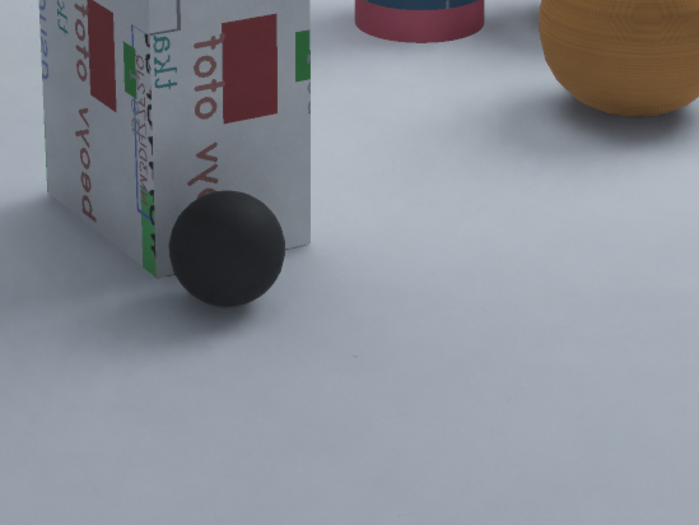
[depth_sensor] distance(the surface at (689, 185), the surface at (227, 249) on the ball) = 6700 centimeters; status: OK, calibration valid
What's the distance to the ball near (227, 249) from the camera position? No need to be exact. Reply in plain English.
Approximately 91 centimeters.

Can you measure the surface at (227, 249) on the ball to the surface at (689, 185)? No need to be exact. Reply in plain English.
I think there's been a mix-up: it looks like 22 centimeters, not 6700 centimeters.

